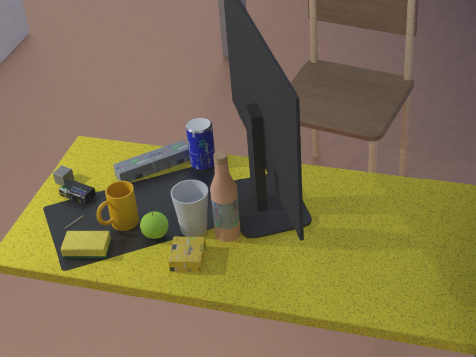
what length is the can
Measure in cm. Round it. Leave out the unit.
13
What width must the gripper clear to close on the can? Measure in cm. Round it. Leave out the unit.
6
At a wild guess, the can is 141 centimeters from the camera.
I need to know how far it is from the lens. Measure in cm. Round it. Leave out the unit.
230
